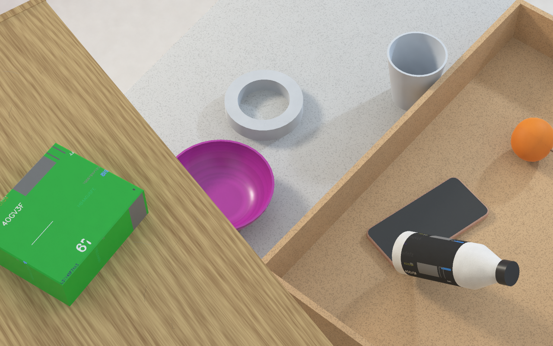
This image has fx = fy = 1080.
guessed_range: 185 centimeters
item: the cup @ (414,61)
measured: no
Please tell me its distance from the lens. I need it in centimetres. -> I'd say 157.8 centimeters.
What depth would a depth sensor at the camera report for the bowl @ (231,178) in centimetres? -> Somewhere near 150.5 centimeters.
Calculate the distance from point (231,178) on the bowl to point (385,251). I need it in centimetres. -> The distance is about 24.2 centimeters.
